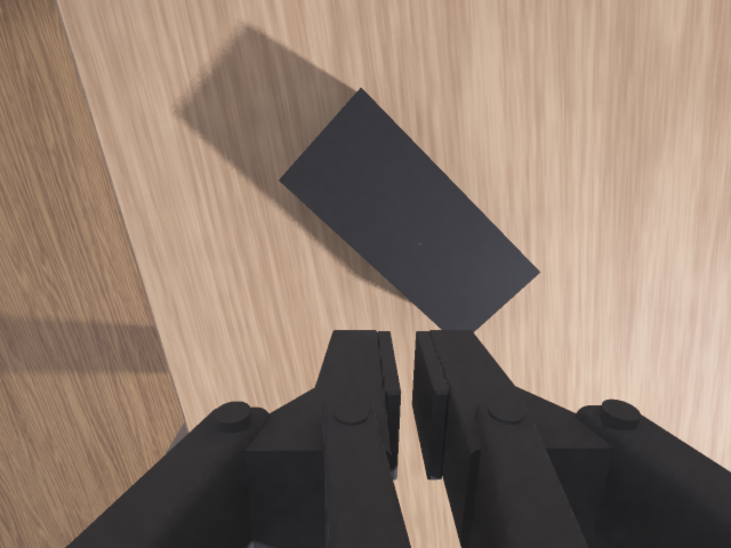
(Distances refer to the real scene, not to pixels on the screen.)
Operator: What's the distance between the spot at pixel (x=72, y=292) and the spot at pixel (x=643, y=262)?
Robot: ~97.9cm
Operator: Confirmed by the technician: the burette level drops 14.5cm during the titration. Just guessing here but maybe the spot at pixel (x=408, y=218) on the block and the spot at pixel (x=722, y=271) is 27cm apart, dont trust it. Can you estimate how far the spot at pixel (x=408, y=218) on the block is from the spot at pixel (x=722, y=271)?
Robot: Just about 12.8cm.
